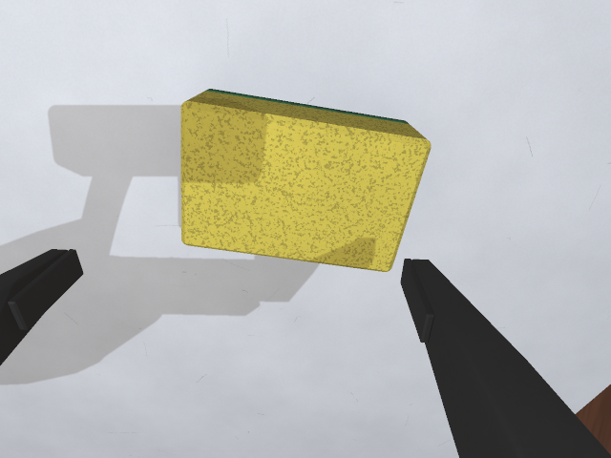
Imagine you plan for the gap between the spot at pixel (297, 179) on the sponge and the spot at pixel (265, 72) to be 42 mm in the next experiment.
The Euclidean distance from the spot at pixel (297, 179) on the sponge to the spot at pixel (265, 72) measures 51 mm.
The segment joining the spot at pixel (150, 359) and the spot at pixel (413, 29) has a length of 228 mm.
